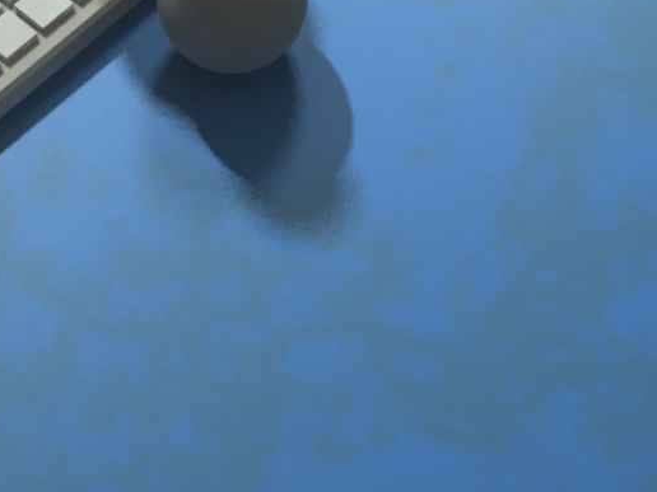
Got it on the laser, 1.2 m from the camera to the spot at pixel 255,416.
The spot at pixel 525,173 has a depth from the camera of 1.24 m.
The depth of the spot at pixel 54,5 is 1.26 m.
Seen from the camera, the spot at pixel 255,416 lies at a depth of 1.2 m.
